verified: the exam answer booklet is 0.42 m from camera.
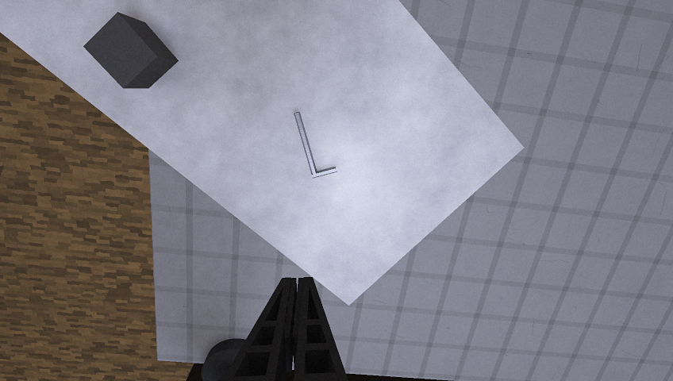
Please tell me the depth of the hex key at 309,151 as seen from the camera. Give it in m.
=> It's 0.352 m away.
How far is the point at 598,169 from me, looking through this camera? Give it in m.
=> Looks like 0.383 m.
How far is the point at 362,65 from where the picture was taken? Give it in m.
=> I'd say 0.333 m.
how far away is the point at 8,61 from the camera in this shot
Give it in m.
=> Its depth is about 1.134 m.
